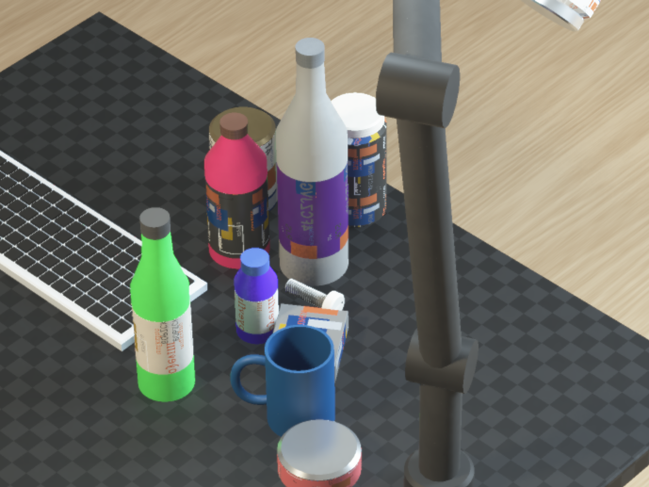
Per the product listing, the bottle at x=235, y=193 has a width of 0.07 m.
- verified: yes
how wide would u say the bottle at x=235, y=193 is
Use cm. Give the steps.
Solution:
True span ≈ 7.0 cm (from the question)
So the width is 7.0 cm.
